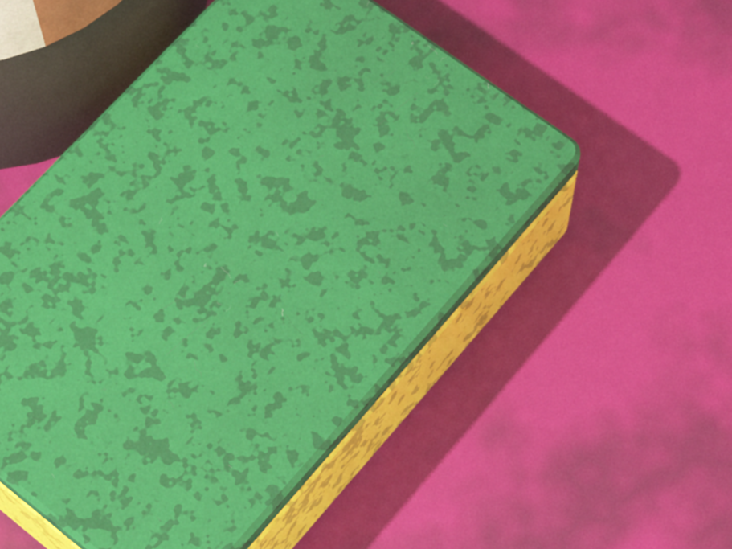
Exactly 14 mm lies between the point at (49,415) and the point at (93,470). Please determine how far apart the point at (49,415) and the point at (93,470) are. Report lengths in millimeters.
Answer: 14 mm
